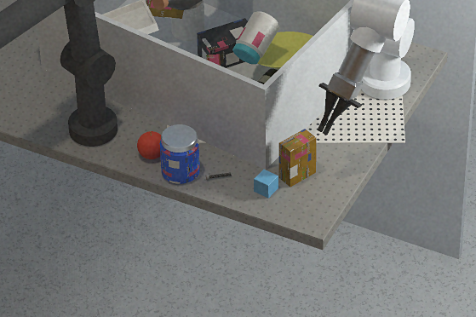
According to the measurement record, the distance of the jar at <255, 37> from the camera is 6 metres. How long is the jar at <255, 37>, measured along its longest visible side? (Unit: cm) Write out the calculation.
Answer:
Distance ≈ 600.0 cm (from the question)
Opposite edges: (242, 60), (269, 15)
Span in pixels = sqrt((269 - 242)^2 + (60 - 15)^2) = 52 px
Focal length ≈ 2040 px
True span = distance * span in pixels / focal length = 600.0 * 52 / 2040 = 15.3 cm
